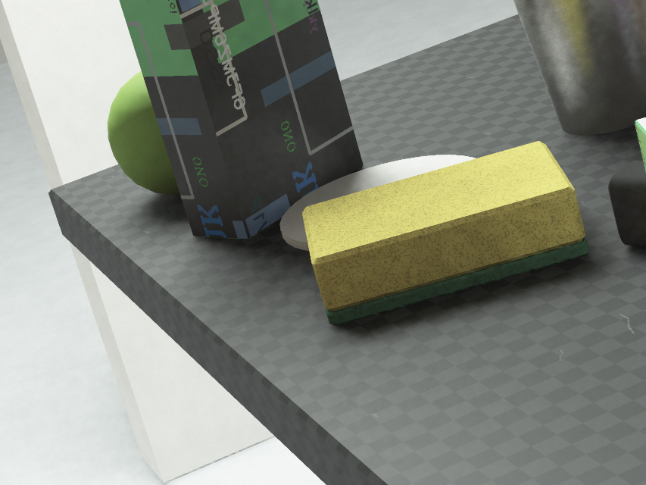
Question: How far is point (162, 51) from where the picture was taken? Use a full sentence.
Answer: Point (162, 51) has a depth from the camera of 0.887 m.

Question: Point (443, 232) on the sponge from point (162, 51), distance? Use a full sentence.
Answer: The straight-line distance between point (443, 232) on the sponge and point (162, 51) is 0.192 m.

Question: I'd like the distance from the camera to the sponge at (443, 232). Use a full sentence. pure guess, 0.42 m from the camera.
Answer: The camera sees the sponge at (443, 232) at a depth of 0.767 m.

